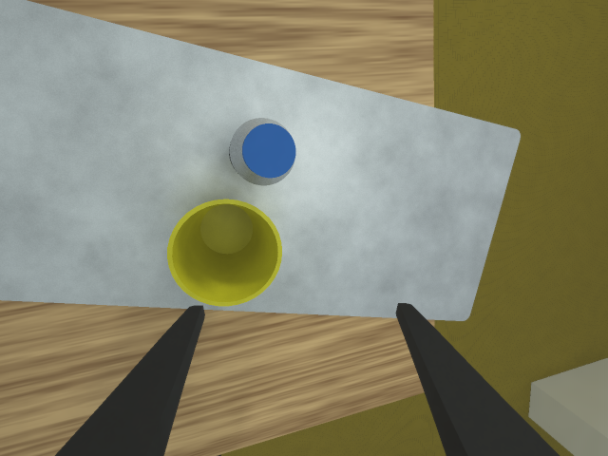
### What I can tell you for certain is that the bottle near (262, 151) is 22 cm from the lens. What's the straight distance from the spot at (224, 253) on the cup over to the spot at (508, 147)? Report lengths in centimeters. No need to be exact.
~41 cm

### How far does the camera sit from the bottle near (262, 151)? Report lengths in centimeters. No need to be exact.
22 cm

